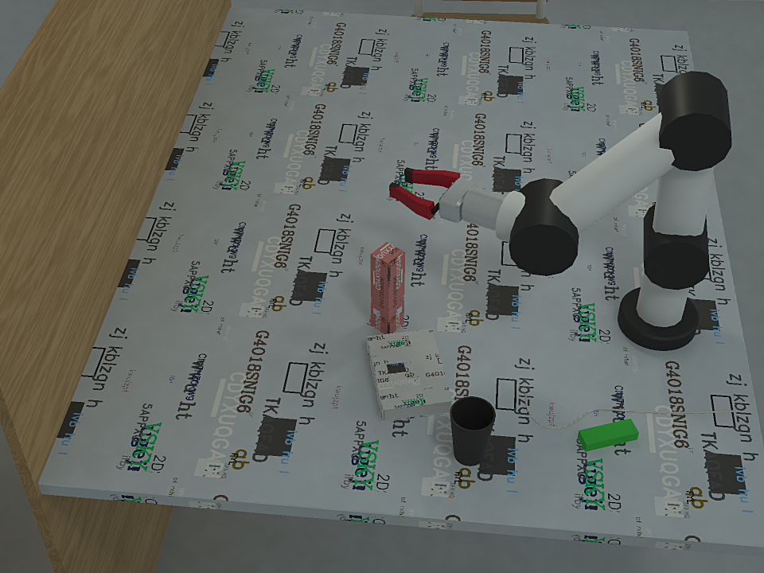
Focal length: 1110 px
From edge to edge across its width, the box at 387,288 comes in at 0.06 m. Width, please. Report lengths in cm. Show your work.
True size = 6.0 cm (as stated)
Answer: 6.0 cm
